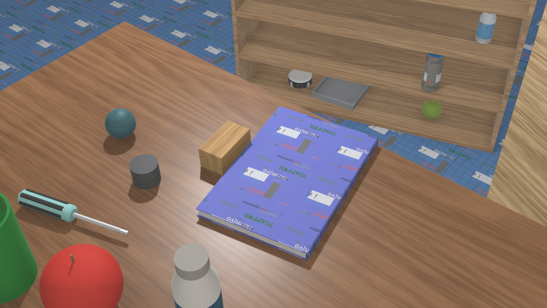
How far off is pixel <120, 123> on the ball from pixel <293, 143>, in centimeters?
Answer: 22.1 centimetres.
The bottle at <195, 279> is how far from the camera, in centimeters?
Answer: 54.5 centimetres.
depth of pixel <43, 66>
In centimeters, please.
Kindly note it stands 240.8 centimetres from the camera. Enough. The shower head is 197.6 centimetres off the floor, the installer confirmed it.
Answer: 240.8 centimetres.
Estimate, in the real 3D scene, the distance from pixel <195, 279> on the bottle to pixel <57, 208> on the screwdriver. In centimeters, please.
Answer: 25.8 centimetres.
